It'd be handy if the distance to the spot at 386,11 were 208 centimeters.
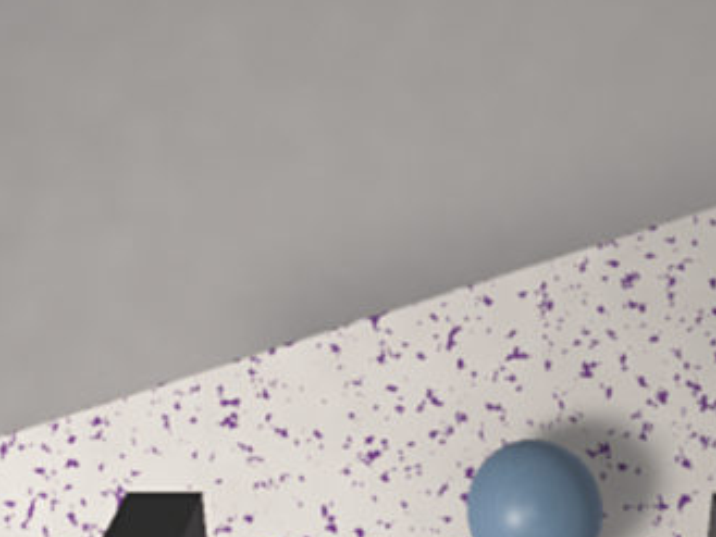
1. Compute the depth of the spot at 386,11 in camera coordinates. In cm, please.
127 centimeters
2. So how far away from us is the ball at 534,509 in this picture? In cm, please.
42 centimeters
